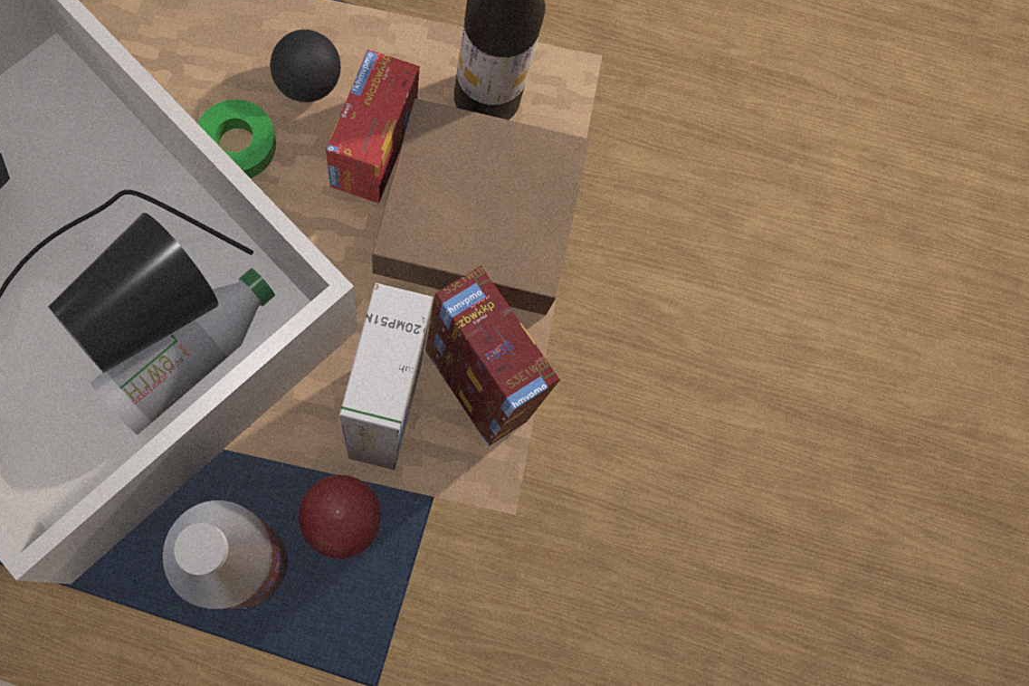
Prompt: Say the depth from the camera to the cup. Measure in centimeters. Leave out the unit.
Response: 69.8

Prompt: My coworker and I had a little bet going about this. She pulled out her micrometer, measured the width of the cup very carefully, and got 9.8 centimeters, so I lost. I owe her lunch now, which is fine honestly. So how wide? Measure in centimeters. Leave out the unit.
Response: 9.8

